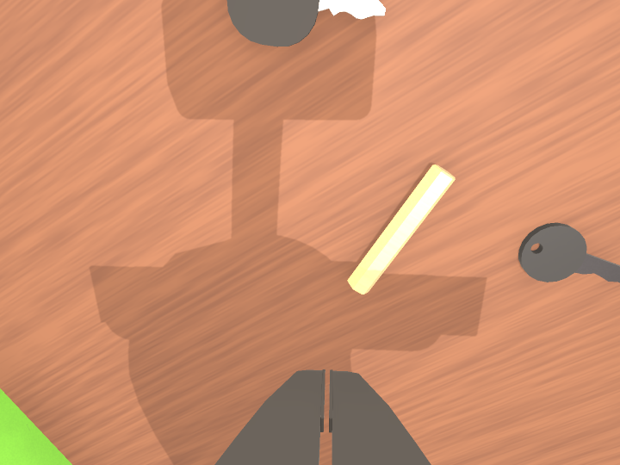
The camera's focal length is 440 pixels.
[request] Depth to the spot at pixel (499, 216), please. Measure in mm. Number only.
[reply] 153
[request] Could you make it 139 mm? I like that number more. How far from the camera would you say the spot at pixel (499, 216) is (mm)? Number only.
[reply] 153
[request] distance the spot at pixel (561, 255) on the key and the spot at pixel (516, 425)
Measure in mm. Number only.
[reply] 82
